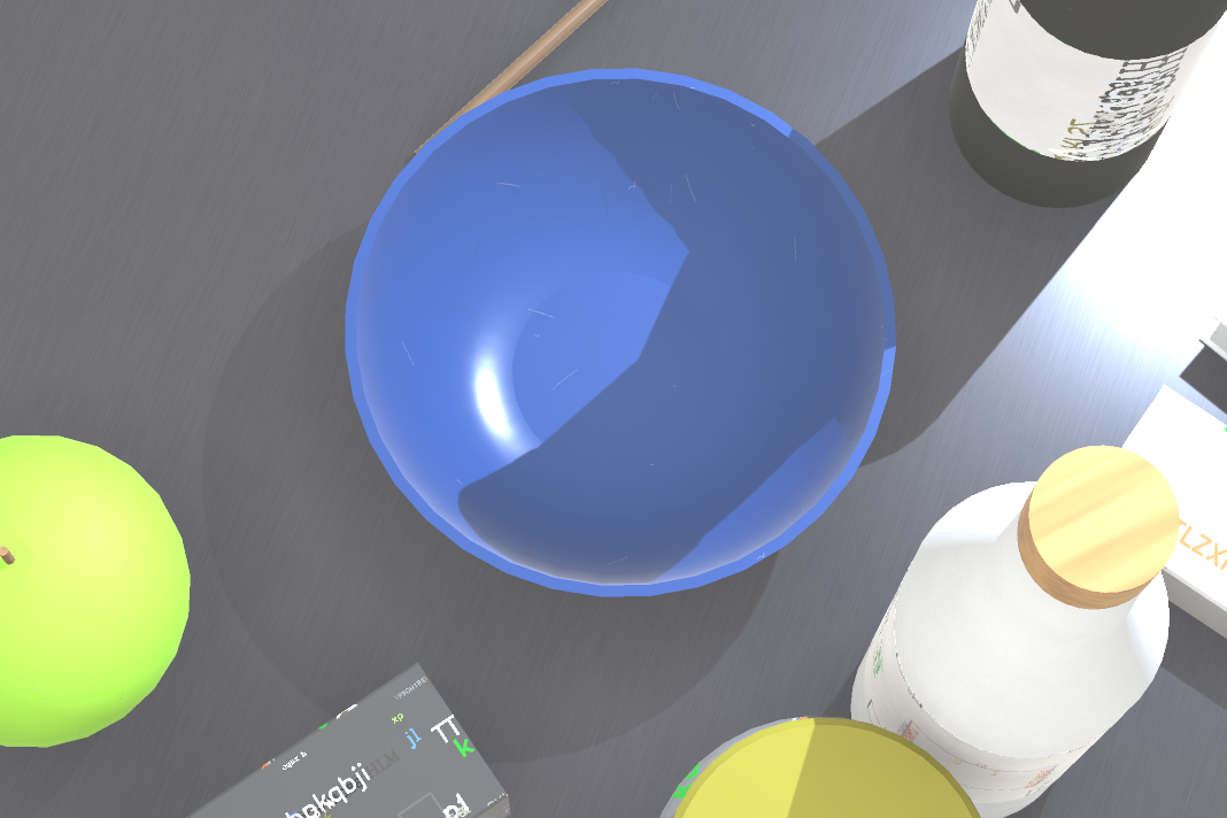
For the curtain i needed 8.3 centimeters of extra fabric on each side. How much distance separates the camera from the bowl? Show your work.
Physical size ≈ 14.4 cm
Opposite edges: (346, 332), (895, 332)
Size in the image = 895 - 346 = 549 px
Focal length ≈ 3190 px
Depth = focal length * physical size / size in the image = 3190 * 14.4 / 549 = 83.7 cm
